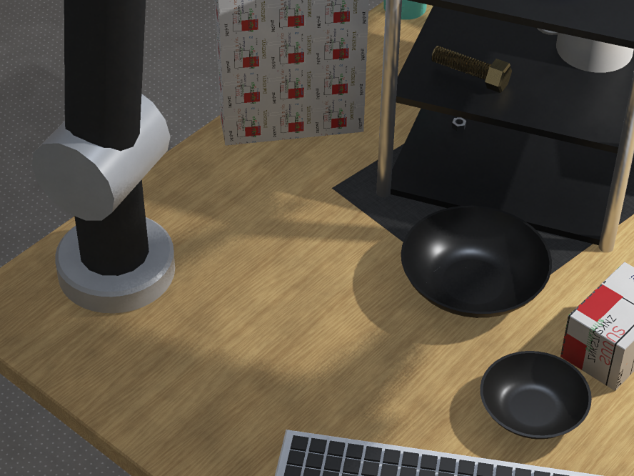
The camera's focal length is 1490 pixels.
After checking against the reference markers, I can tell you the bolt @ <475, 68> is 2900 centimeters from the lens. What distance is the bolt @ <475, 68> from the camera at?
It looks closer to 170 centimeters, so I'd double-check that 2900 centimeters.
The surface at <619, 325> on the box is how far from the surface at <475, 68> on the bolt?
34 centimeters
